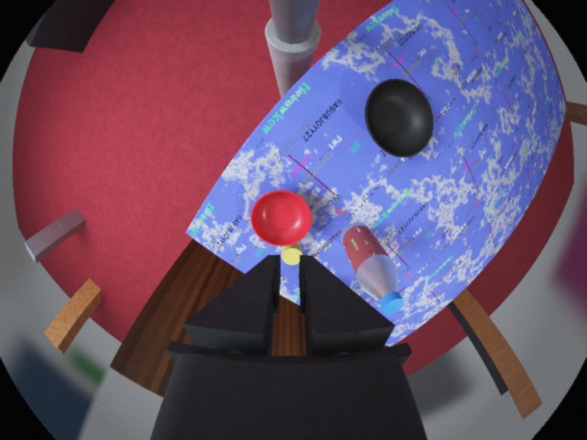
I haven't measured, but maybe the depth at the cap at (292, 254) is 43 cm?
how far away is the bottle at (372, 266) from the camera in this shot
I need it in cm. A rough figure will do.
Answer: The depth is 26 cm.
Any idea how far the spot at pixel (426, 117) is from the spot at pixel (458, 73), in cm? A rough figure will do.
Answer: 18 cm
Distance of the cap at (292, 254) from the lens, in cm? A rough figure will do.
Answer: 38 cm, roughly.
